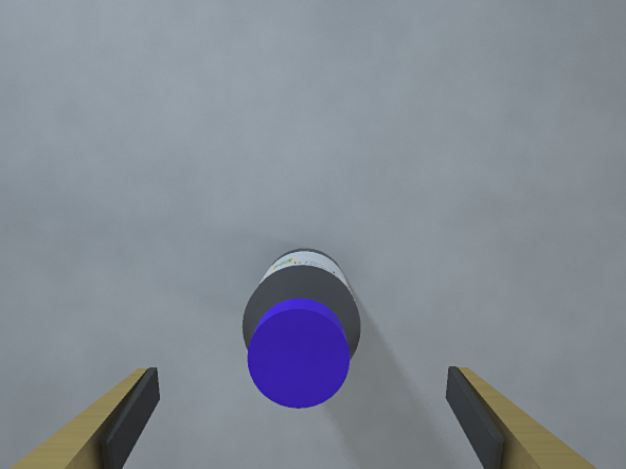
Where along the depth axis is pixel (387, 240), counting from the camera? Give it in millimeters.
212
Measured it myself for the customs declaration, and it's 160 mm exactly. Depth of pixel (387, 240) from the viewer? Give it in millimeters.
160
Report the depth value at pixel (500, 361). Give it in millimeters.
164
